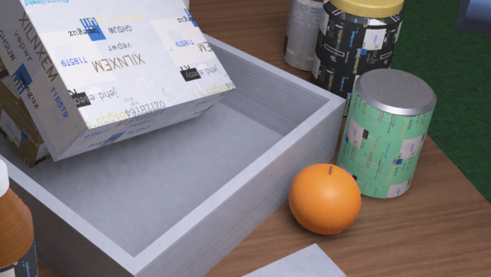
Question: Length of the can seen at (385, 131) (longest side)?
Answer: 12.6 centimetres.

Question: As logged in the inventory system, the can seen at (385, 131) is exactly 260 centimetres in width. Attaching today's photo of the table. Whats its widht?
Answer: That 260 centimetres doesn't fit this picture. I'd estimate 7.1 centimetres.

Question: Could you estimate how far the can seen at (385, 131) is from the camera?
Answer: 59.1 centimetres.

